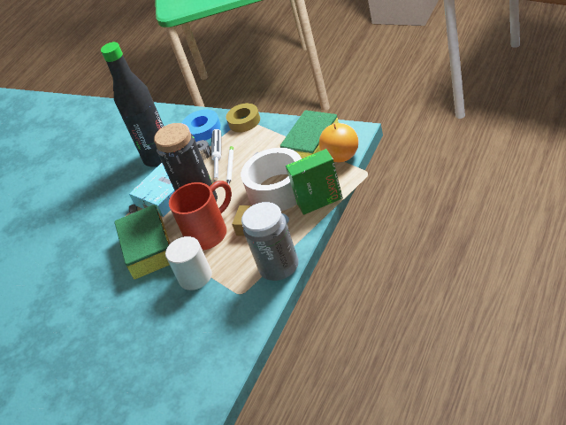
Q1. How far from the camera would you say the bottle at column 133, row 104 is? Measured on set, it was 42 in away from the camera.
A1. You said it's 42 in.

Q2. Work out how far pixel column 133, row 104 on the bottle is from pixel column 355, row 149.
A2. It comes to 12.2 in.

